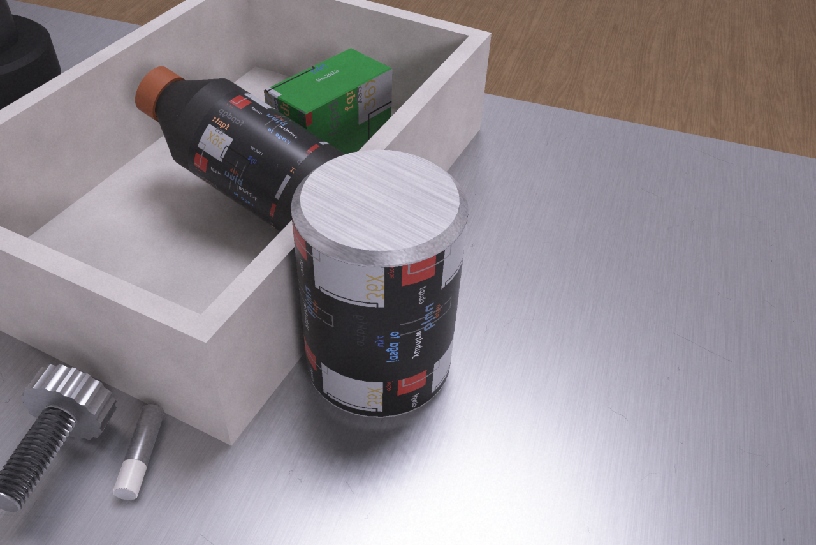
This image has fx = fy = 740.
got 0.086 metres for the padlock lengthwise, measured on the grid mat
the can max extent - 0.125 metres
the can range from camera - 0.287 metres
